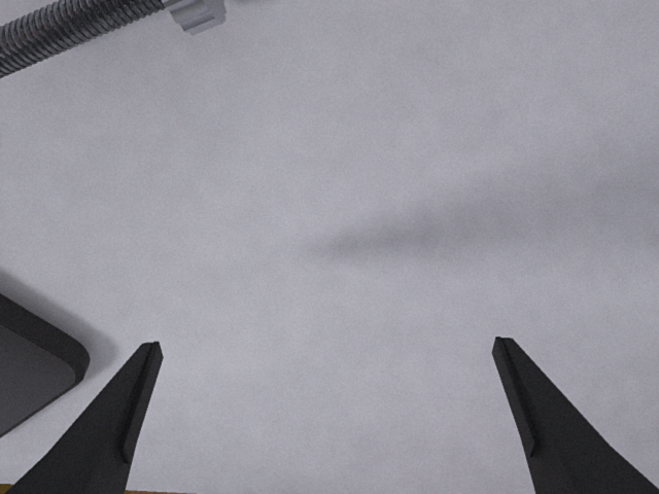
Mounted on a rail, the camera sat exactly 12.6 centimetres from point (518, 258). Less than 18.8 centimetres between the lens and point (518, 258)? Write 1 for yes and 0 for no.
1

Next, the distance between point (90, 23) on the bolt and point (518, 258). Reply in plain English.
Measured in 3D, the distance from point (90, 23) on the bolt to point (518, 258) is 9.9 centimetres.

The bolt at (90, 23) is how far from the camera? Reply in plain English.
Measured from the camera, the bolt at (90, 23) is 8.1 centimetres away.

